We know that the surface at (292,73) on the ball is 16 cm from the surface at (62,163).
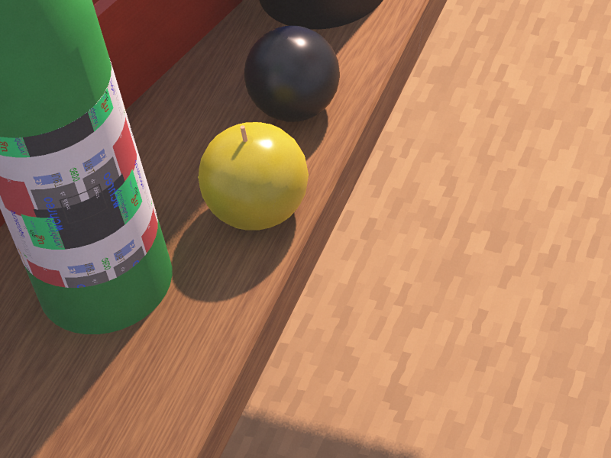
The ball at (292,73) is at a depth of 71.3 cm.
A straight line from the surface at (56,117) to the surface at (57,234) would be 6.6 cm long.
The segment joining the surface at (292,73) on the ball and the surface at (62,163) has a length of 16 cm.
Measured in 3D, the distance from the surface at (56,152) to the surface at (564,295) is 87 cm.
